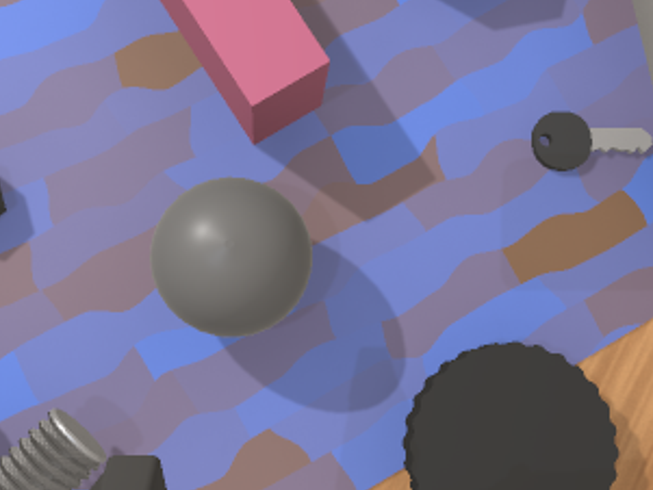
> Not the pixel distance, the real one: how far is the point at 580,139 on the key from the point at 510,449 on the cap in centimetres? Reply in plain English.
9.7 cm
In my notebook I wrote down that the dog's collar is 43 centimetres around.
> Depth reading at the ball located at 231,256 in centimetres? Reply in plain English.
20.9 cm or so.
